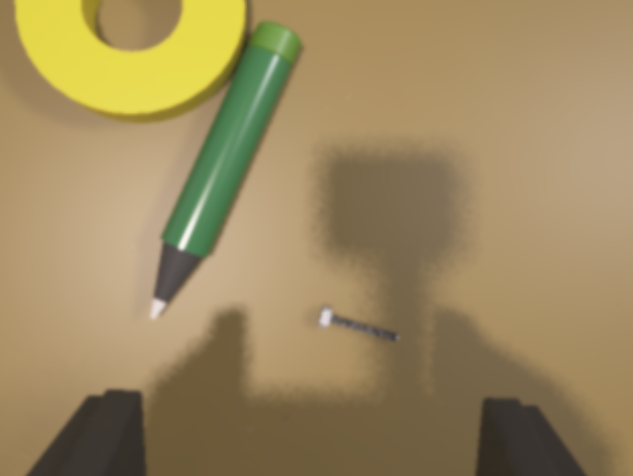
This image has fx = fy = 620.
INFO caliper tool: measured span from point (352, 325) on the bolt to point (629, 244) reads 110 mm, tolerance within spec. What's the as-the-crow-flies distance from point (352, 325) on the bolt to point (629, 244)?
110 mm.

